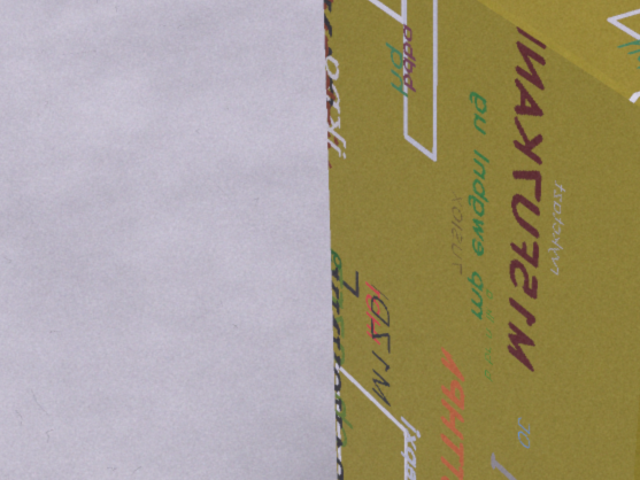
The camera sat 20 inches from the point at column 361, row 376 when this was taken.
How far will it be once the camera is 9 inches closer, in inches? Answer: Going by the figure you gave, it's 11 inches.
